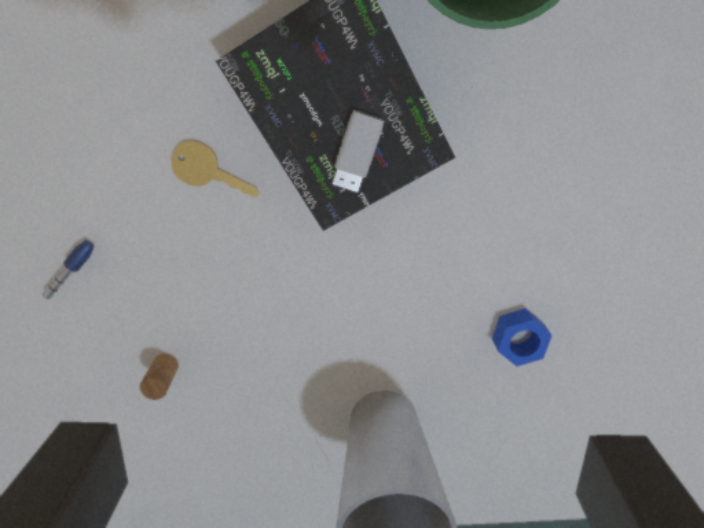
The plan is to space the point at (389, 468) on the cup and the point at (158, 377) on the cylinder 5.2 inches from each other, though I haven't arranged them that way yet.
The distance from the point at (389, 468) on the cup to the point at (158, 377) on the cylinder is 6.3 inches.
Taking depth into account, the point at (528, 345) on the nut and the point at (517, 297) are 1.4 inches apart.
